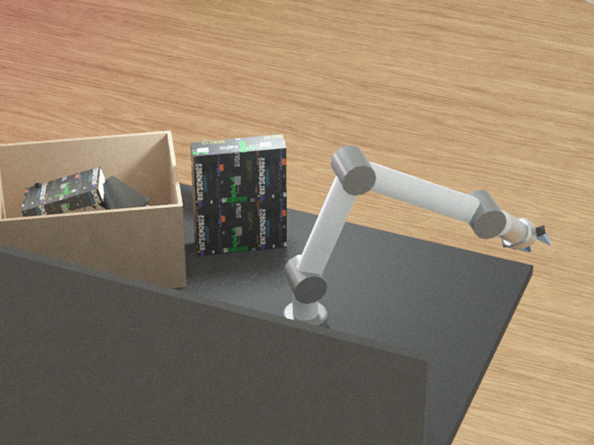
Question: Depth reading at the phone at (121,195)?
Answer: It's 372 cm away.

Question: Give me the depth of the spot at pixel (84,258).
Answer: That's 367 cm.

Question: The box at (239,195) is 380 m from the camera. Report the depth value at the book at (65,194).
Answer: Depth: 372 cm.

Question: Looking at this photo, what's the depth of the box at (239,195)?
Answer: About 377 cm, going by the photo. Is 380 m a typo?

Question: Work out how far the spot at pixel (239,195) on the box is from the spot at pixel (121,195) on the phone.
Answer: Around 26 cm, point to point.

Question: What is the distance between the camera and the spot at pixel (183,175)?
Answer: Estimated at 571 cm.

